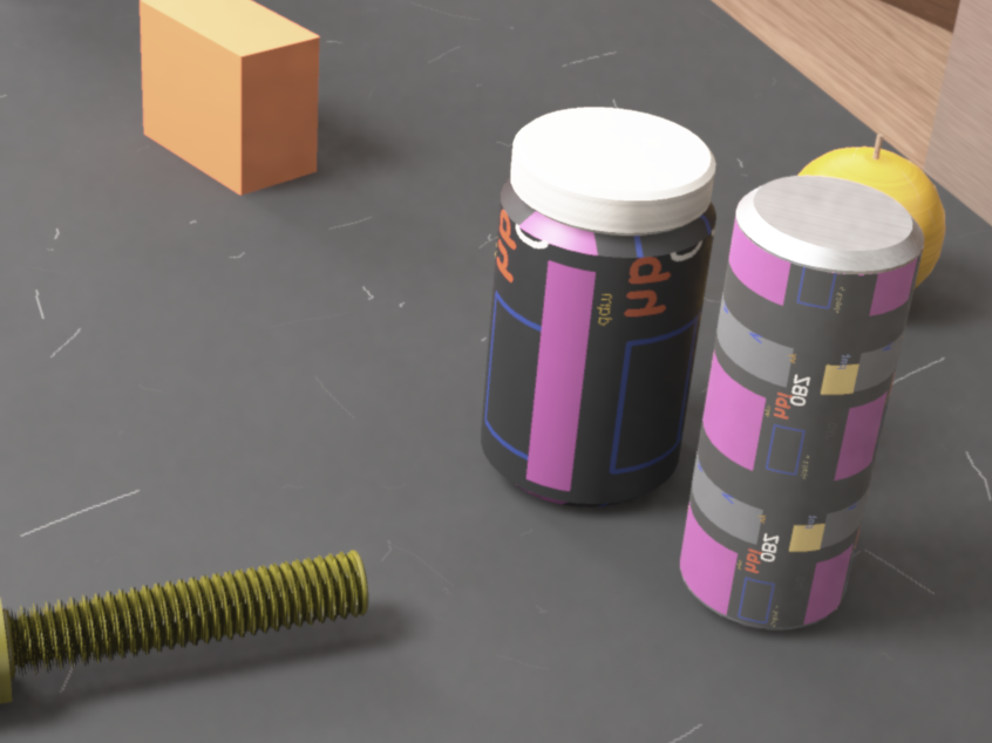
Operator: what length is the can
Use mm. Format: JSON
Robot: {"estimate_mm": 139}
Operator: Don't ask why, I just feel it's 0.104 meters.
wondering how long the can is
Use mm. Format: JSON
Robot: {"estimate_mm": 139}
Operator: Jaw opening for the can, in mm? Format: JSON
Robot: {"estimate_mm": 52}
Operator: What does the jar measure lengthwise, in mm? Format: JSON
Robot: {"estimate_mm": 130}
